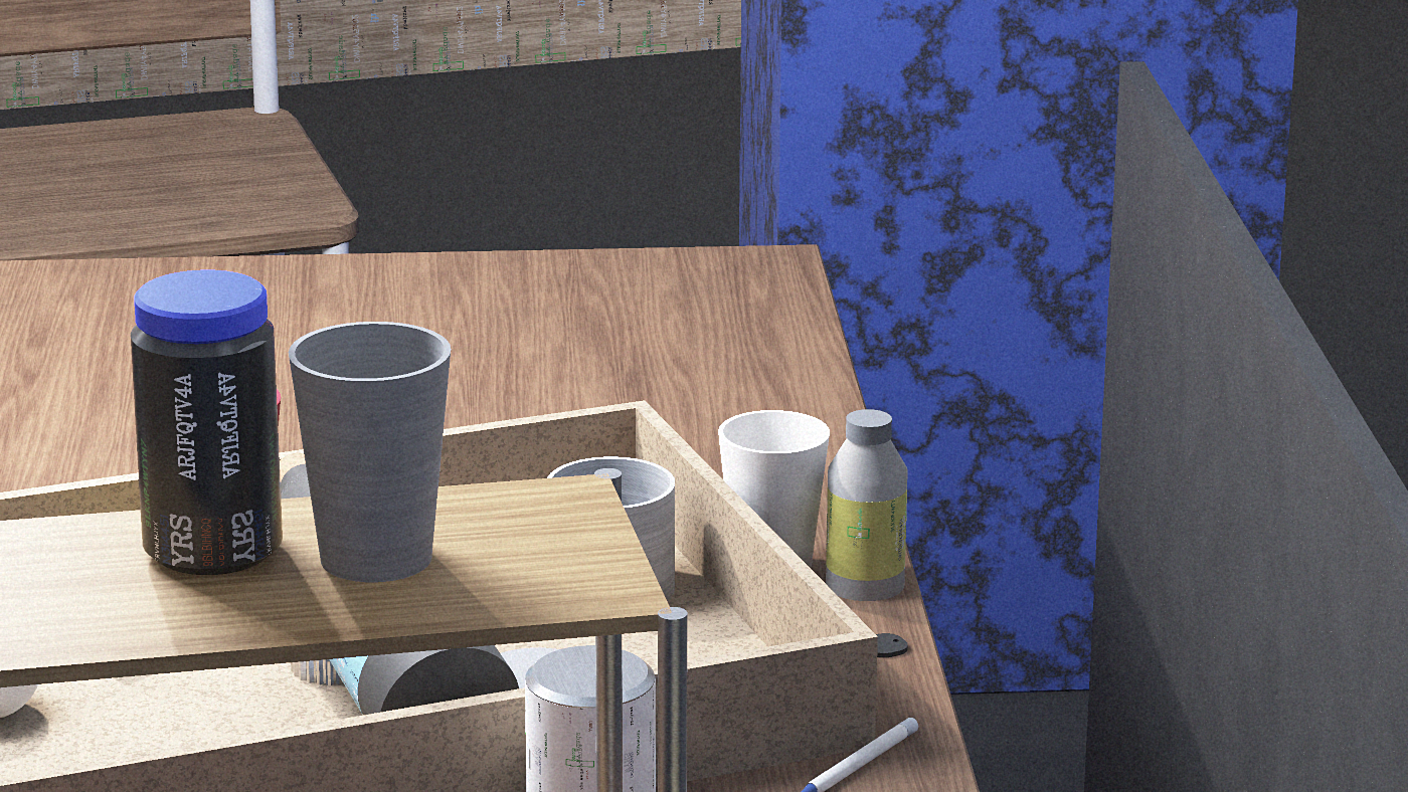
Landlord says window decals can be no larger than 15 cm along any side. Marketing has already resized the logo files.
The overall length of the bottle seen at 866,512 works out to 13 cm.
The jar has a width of 6 cm.
